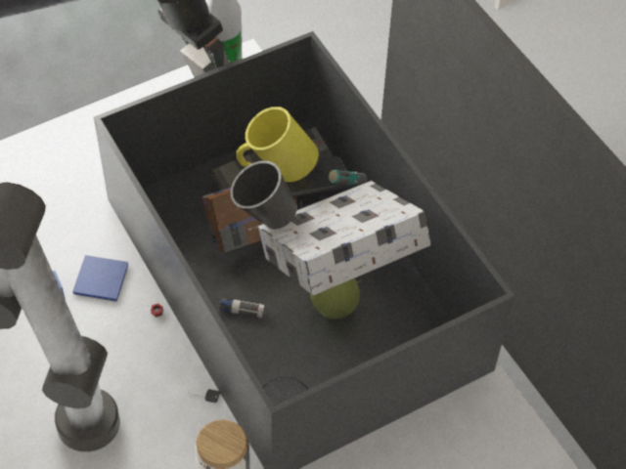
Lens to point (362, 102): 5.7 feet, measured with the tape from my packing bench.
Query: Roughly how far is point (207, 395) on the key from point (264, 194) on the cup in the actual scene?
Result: 0.9 feet
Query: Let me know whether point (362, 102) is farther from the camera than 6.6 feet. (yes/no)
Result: No.
